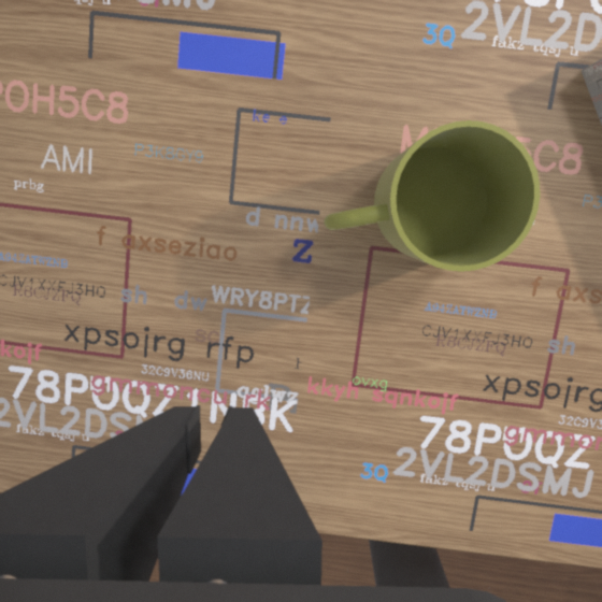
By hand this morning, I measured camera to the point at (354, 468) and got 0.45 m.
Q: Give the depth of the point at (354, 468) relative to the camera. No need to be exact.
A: 0.45 m
